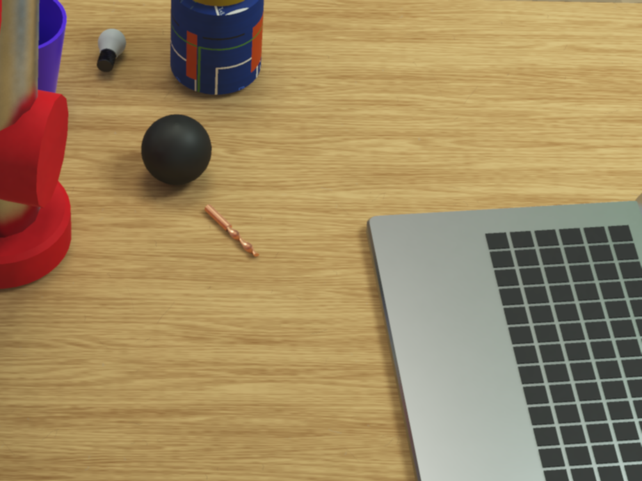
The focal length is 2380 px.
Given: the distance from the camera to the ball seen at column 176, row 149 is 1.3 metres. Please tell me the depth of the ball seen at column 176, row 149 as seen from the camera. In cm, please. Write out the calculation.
Depth ~ 130.0 cm (given)
Answer: 130.0 cm
